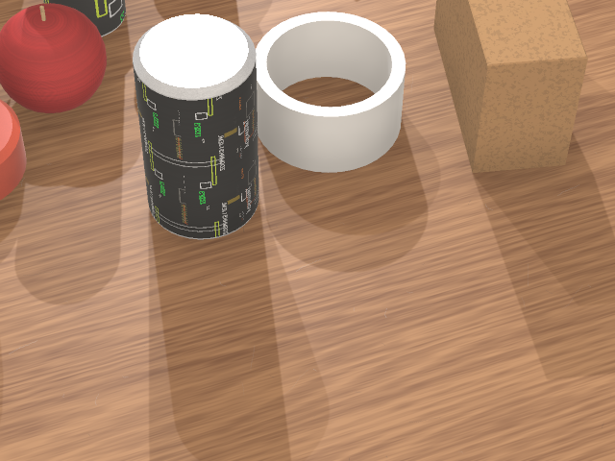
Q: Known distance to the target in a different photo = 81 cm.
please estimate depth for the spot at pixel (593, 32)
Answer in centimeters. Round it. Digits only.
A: 97
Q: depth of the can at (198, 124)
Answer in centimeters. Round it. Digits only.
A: 77
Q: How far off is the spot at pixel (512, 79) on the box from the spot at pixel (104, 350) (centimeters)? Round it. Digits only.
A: 28
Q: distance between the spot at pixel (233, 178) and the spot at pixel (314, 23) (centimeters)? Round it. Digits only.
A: 14
